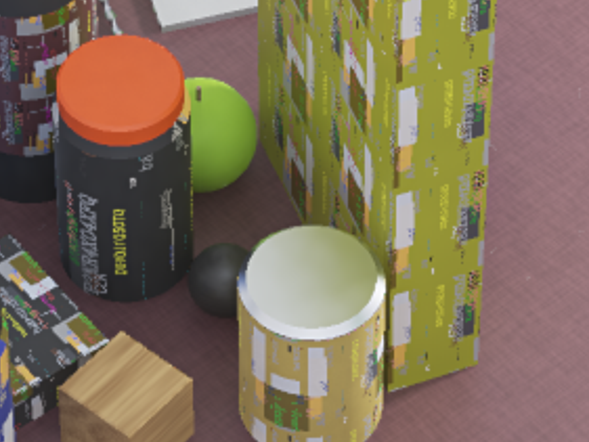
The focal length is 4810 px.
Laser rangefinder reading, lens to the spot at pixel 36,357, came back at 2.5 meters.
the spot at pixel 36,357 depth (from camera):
2.5 meters
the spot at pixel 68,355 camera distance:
2.5 meters
